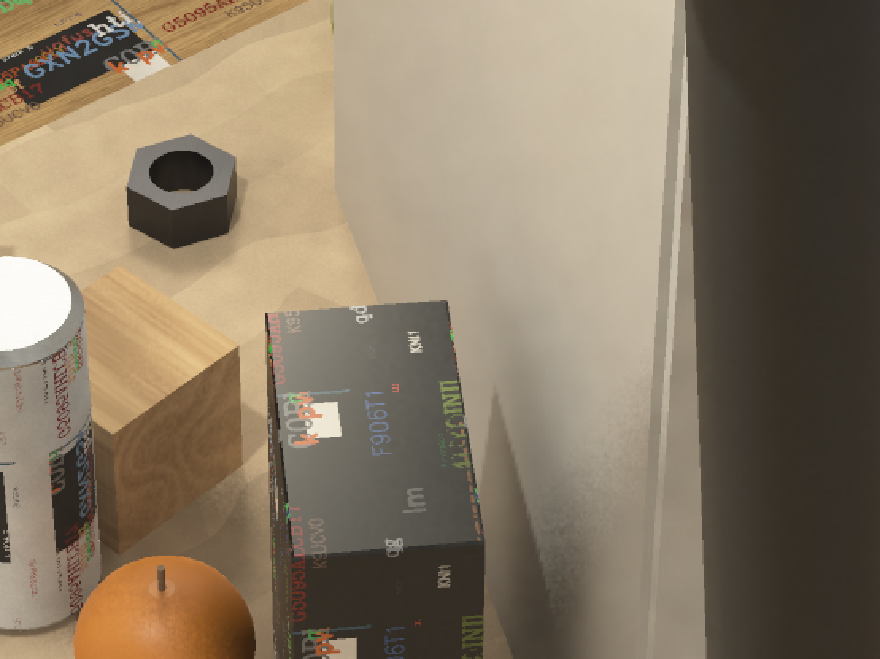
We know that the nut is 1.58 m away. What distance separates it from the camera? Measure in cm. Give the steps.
Distance = 158.0 cm (from the question)
There's nothing to calculate: the depth is 158.0 cm.
